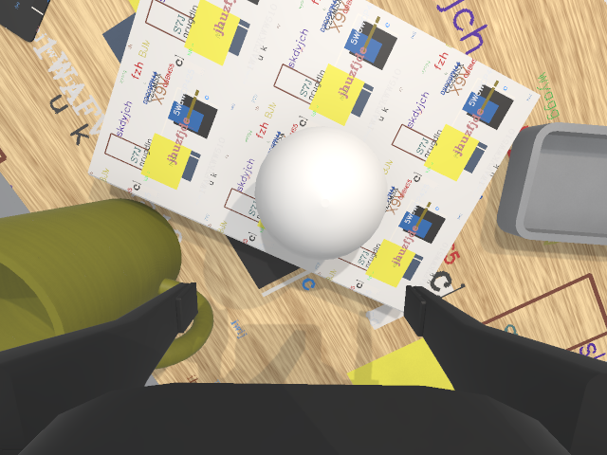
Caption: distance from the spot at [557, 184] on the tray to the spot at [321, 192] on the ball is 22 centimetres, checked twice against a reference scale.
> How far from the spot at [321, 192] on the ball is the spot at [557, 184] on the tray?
22 centimetres.
